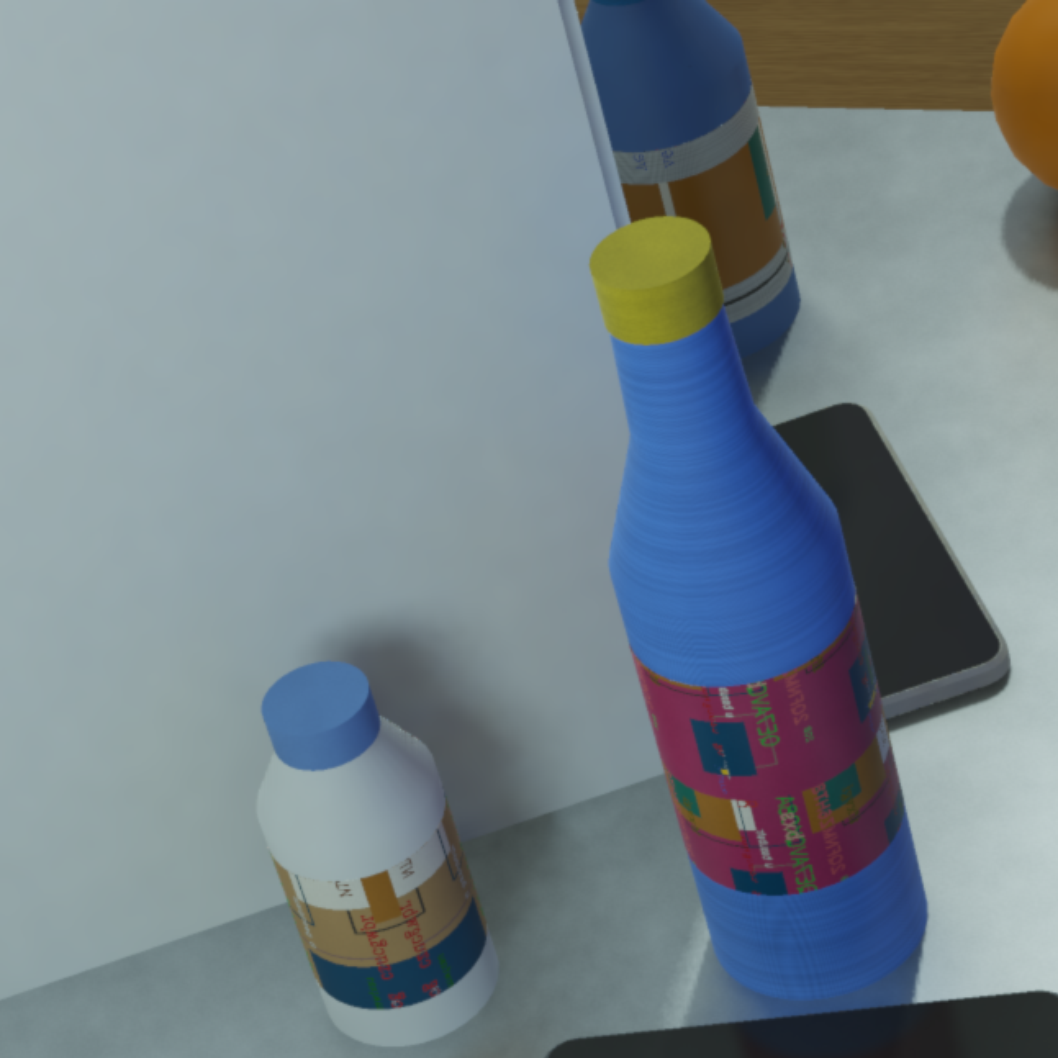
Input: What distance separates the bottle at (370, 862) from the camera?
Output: 1106 mm.
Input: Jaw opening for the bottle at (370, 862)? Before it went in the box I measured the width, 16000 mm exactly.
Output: About 50 mm, going by the photo. Is 16000 mm a typo?
